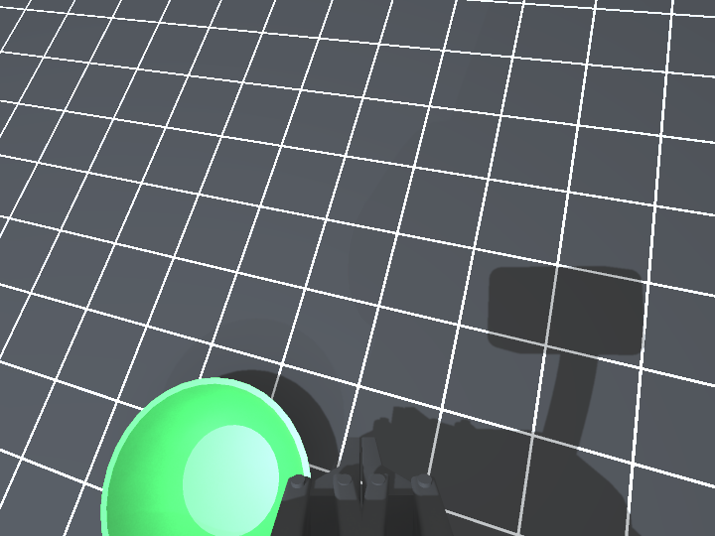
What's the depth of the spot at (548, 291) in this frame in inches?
Around 8.6 inches
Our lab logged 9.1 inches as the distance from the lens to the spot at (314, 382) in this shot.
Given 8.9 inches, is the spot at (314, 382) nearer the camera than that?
No
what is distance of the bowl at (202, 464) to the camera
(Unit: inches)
Around 8.8 inches
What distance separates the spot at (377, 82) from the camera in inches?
Around 11.2 inches
